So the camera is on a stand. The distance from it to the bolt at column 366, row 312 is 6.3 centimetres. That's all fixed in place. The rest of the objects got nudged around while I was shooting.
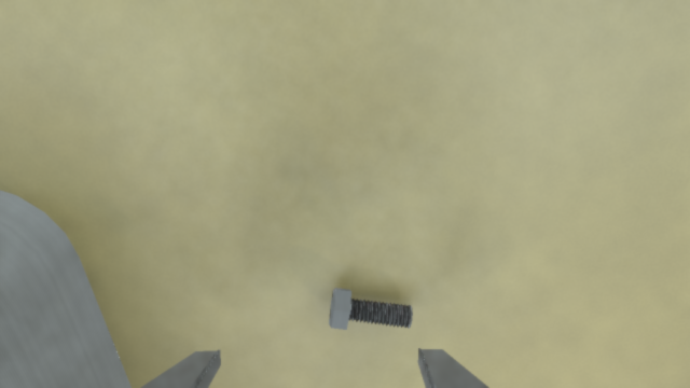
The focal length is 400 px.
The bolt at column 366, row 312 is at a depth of 6.3 centimetres.
